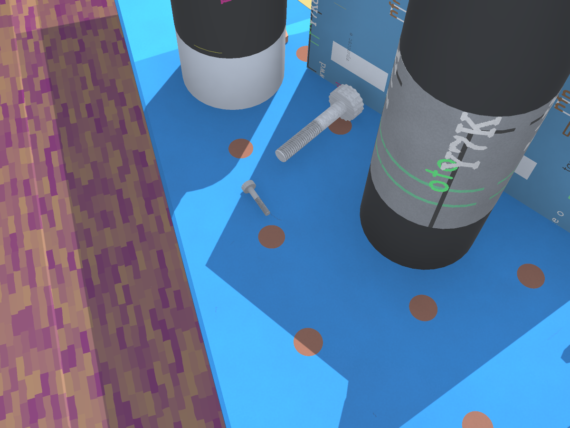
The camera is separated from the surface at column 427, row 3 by 20.3 centimetres.
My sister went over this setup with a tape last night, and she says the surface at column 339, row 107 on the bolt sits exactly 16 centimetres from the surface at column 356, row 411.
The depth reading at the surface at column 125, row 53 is 143 centimetres.
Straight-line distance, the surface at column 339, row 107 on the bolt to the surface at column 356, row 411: 16 centimetres.
